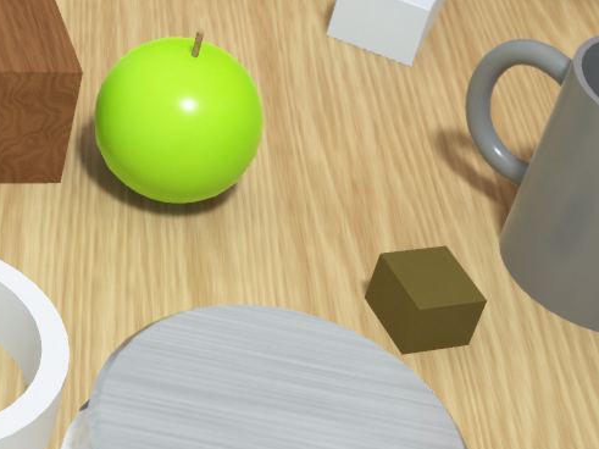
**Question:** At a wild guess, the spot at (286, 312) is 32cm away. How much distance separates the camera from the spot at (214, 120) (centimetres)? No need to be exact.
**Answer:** 57

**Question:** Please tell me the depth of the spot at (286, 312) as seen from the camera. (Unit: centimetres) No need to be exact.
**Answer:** 37

